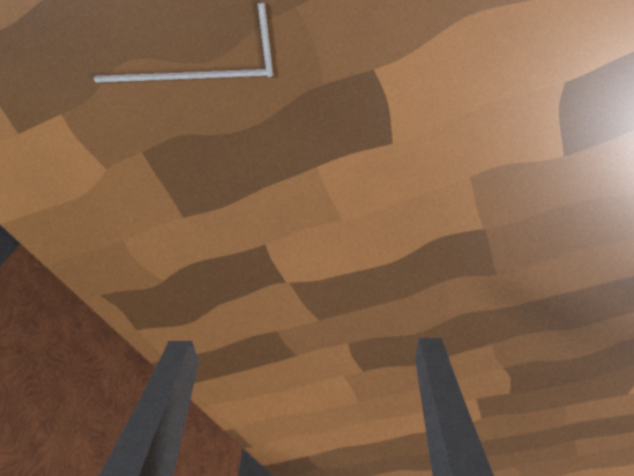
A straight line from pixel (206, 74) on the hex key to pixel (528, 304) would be 0.251 m long.
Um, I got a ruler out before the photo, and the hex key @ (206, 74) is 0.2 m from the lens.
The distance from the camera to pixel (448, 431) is 0.105 m.
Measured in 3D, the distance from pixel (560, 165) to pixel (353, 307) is 0.154 m.
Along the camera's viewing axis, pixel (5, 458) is 0.561 m out.
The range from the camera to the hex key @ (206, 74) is 0.2 m.
